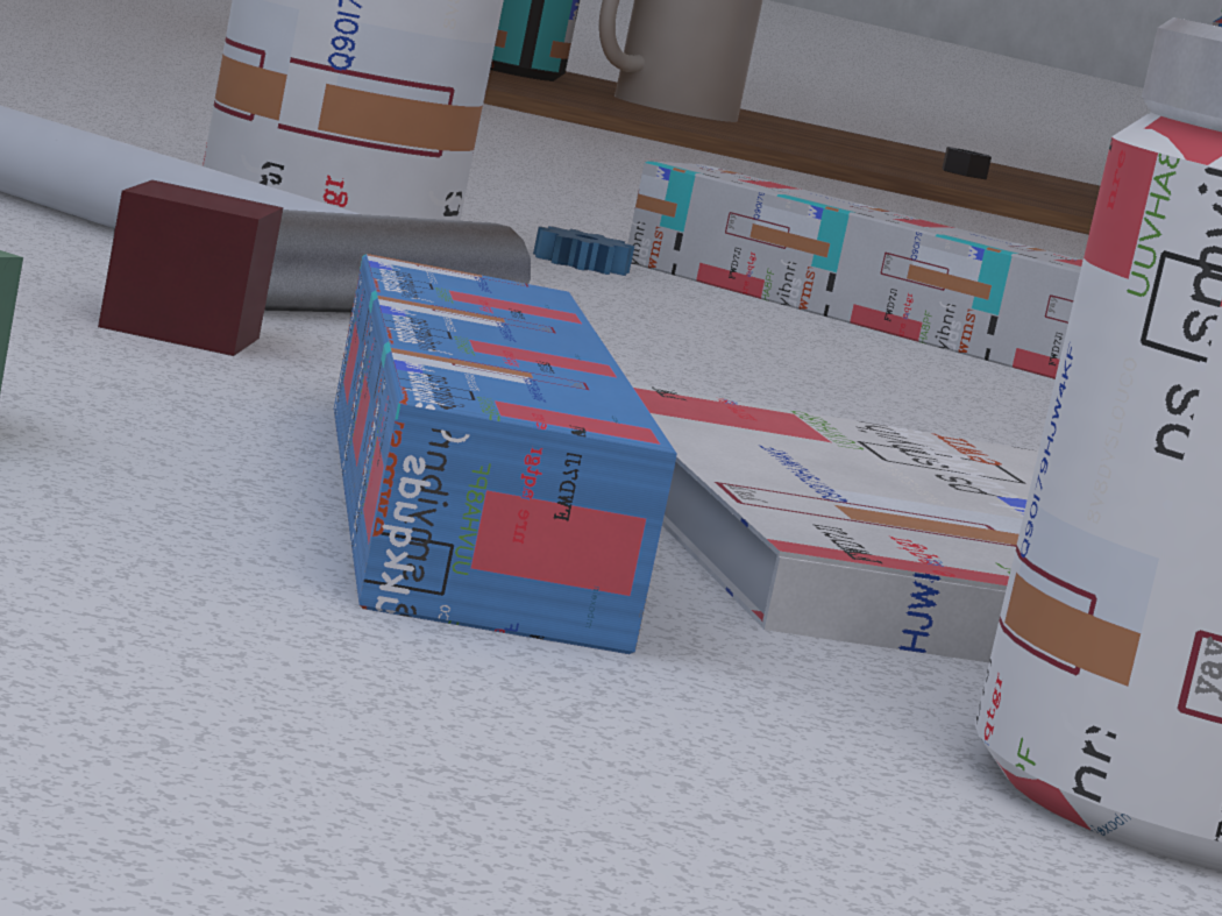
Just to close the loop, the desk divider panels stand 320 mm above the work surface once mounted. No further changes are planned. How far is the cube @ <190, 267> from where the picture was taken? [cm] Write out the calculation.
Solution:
True size ≈ 4.0 cm
Opposite edges: (111, 250), (268, 284)
Size in pixels = √((268 − 111)² + (284 − 250)²) = 161 px
Focal length ≈ 3070 px
Depth = focal length × true size / size in pixels = 3070 × 4.0 / 161 = 76.3 cm
